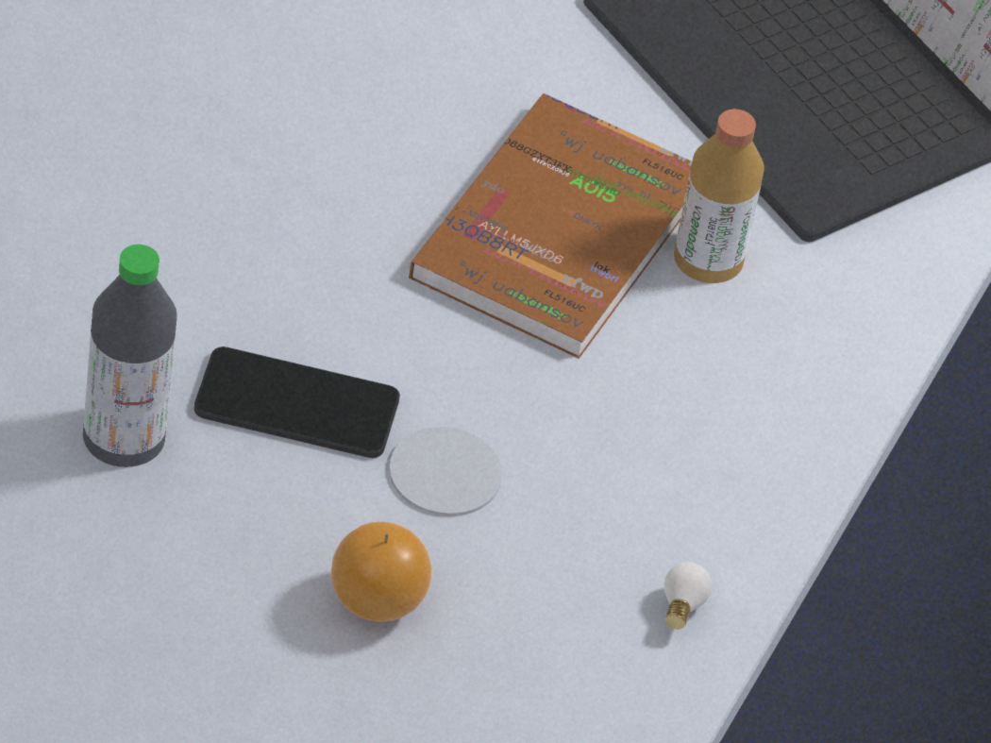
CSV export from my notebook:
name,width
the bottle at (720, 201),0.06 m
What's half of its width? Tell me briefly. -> That comes to 0.03 m.
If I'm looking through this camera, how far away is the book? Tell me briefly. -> 4.38 m from the camera.
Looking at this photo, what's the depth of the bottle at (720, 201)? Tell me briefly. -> 4.31 m from the camera.
